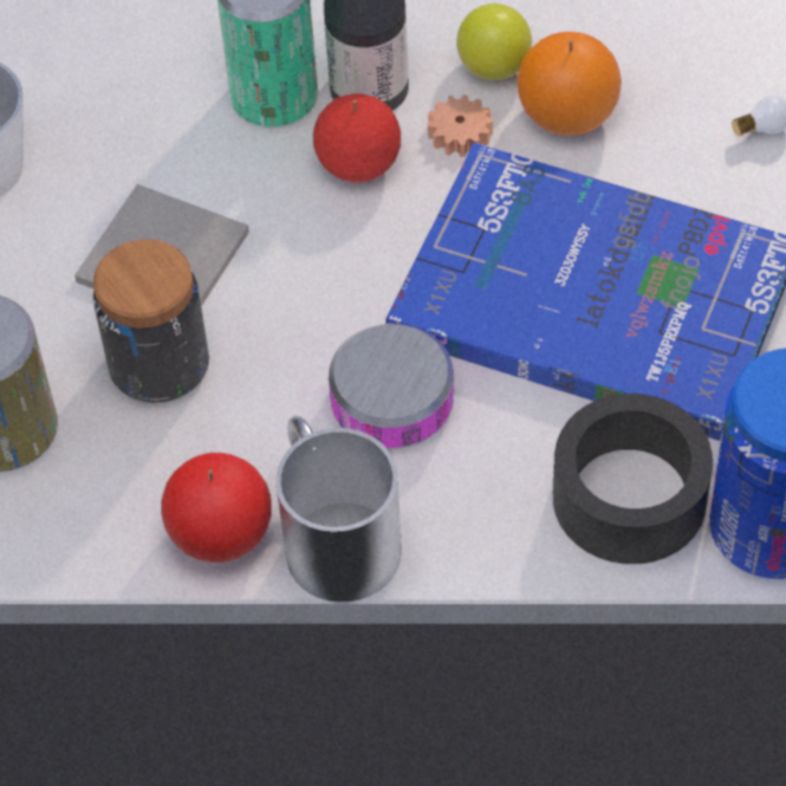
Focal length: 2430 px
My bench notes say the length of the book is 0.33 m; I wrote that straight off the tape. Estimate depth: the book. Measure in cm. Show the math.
True span ≈ 33.0 cm, as given
Edges: (427, 235), (763, 341)
Apparent span = √((763 - 427)² + (341 - 235)²) = 352 px
Depth = focal length × true span / apparent span = 2430 × 33.0 / 352 = 227.8 cm
